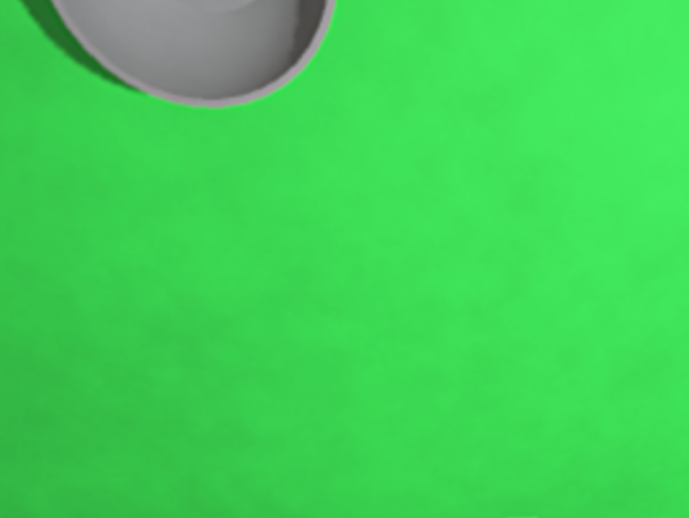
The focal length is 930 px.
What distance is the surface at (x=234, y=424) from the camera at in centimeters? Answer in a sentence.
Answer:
Along the camera's viewing axis, the surface at (x=234, y=424) is 51.1 centimeters out.
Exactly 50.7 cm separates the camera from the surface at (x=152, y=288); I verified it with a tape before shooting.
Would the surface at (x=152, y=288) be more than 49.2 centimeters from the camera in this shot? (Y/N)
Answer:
Y
